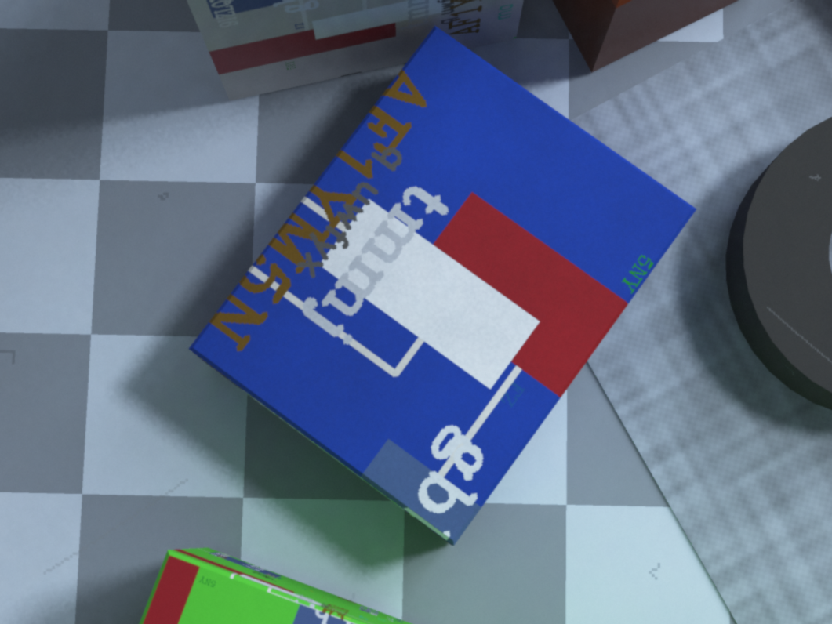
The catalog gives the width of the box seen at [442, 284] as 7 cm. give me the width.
7 cm
